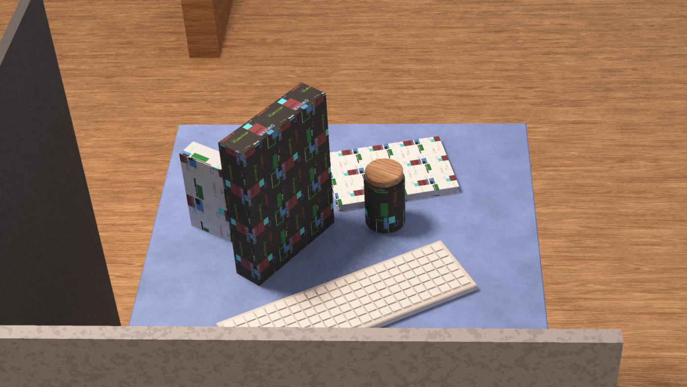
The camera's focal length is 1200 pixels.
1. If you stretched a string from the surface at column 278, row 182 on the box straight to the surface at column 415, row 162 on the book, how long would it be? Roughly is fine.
39 centimeters
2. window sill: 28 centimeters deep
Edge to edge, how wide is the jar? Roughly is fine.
7 centimeters
